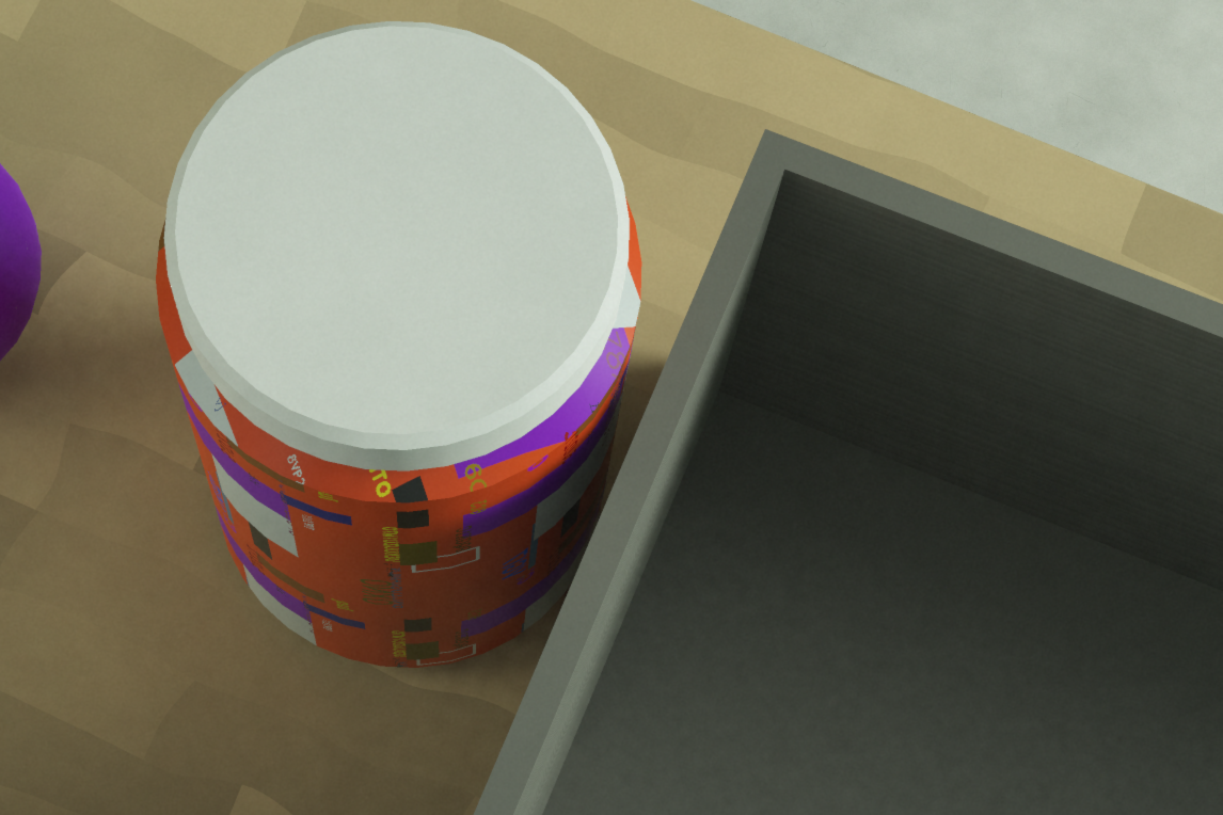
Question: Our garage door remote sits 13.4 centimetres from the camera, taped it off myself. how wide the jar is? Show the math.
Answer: Distance ~ 43.5 cm
Edge pixels: (185, 408), (641, 272)
Span in the image = sqrt((641 - 185)**2 + (408 - 272)**2) = 476 px
Focal length ~ 2560 px
Actual span = distance * span in the image / focal length = 43.5 * 476 / 2560 = 8.1 cm
